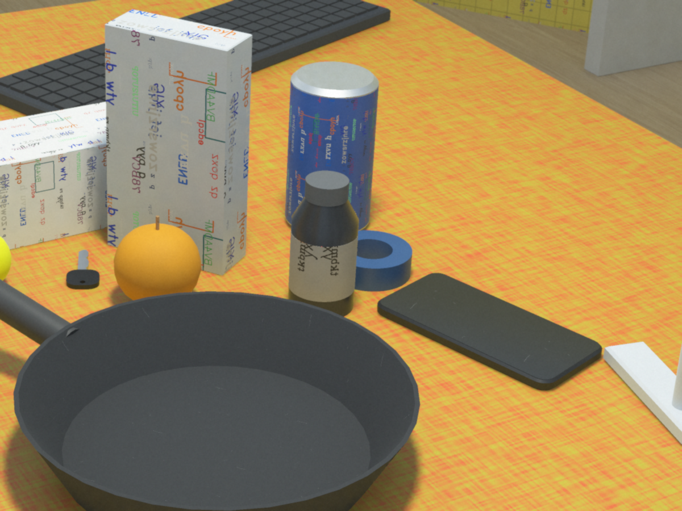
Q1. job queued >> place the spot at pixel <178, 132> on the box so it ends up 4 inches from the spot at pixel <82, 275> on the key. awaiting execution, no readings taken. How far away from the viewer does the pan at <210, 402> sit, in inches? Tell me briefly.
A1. I'd estimate 40.9 inches.

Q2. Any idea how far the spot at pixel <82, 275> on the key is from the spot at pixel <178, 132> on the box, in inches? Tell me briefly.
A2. It comes to 4.9 inches.

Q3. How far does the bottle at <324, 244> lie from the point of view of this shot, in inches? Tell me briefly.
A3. Looks like 44 inches.

